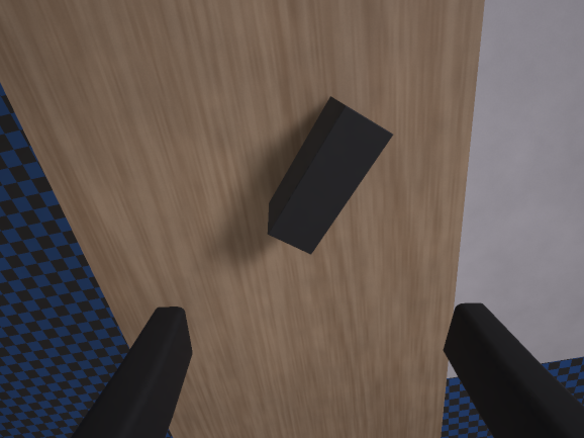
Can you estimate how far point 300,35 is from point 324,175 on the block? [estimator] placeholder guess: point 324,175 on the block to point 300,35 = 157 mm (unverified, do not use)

roughly 92 mm

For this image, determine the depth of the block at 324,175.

roughly 186 mm

